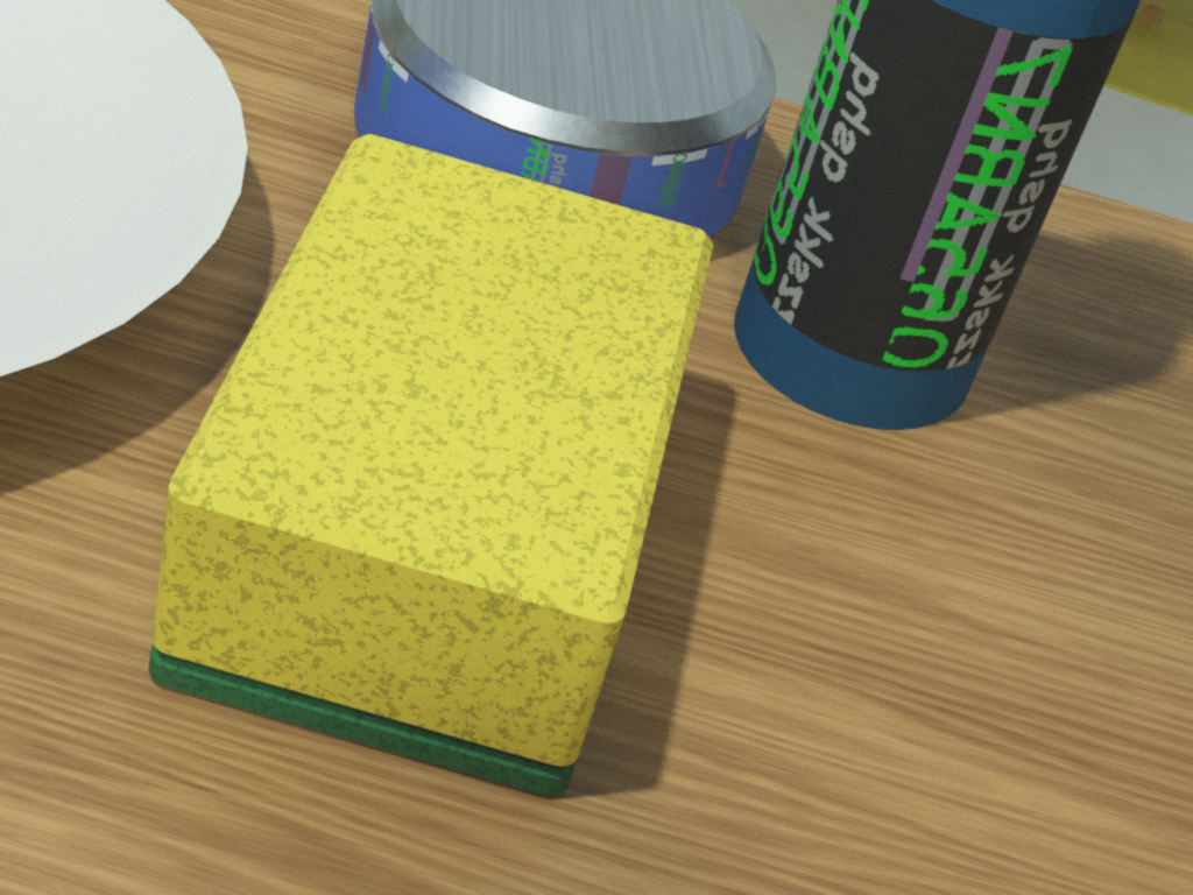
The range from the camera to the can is 39 cm.
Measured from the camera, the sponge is 29 cm away.
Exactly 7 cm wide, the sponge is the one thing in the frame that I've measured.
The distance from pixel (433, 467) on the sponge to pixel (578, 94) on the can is 13 cm.
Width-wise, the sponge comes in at 7 cm.
